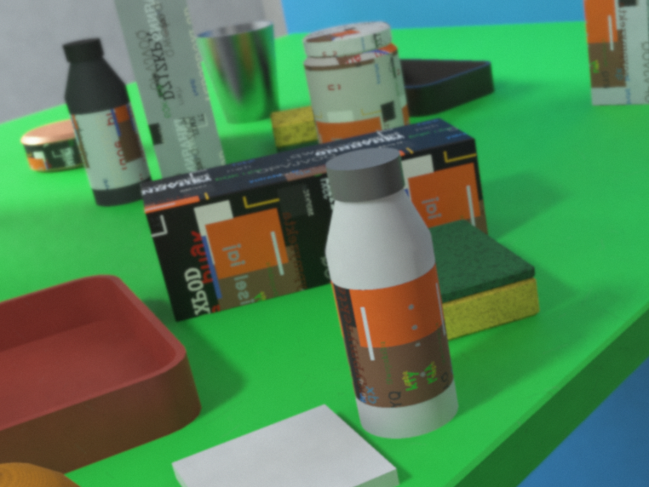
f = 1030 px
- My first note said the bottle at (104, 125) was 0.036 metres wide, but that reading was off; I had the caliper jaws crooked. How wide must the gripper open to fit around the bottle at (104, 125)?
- about 0.049 metres
